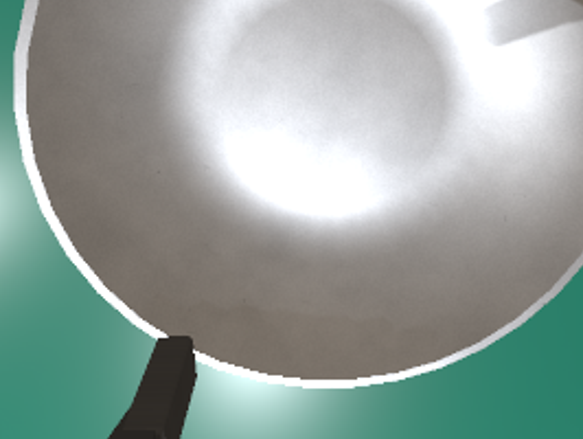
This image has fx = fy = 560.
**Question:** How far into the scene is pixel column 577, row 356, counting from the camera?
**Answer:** 23.1cm

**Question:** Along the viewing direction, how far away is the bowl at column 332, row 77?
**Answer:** 17.7cm

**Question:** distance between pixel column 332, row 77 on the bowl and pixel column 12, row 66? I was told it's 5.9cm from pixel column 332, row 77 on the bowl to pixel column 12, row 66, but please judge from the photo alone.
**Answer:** 10.2cm

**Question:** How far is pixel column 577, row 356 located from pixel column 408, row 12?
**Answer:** 15.9cm

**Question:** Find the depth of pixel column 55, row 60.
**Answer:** 15.2cm

